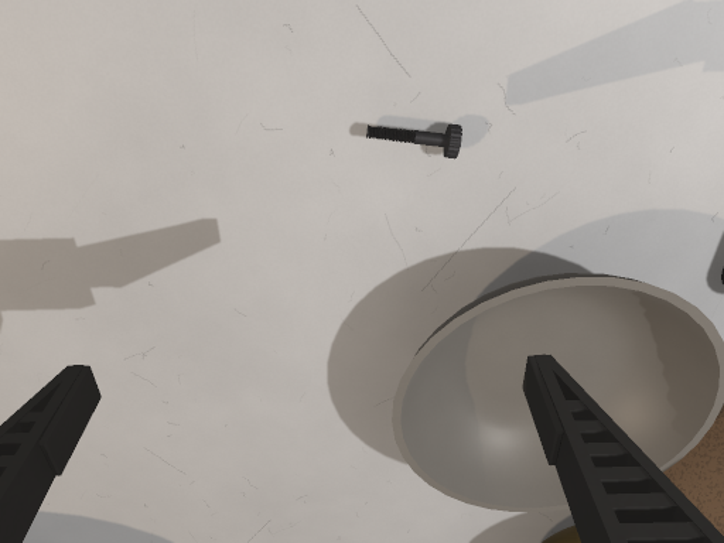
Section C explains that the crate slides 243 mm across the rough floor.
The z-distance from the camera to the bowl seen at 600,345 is 211 mm.
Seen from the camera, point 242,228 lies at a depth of 187 mm.
